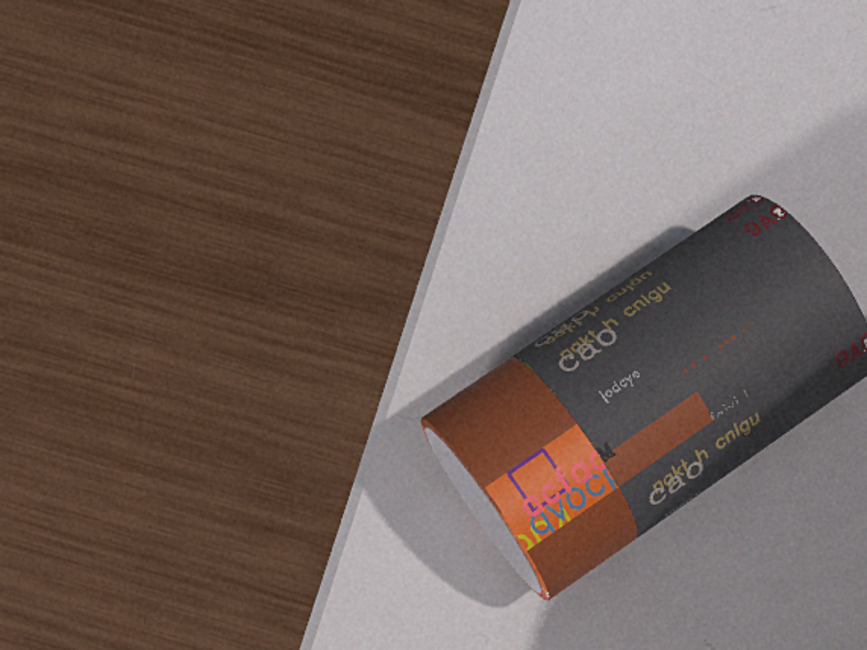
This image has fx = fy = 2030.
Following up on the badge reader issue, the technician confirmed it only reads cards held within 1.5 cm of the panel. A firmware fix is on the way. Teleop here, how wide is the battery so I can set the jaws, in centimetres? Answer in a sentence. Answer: That'd be about 3.2 cm.
